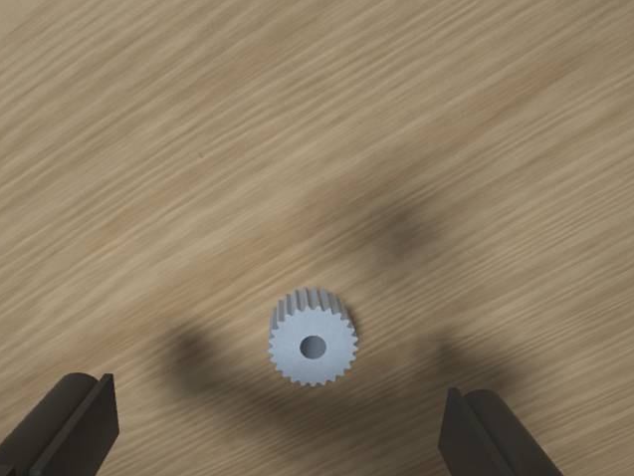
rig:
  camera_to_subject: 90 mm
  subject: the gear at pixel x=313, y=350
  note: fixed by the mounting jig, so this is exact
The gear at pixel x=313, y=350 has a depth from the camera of 90 mm.
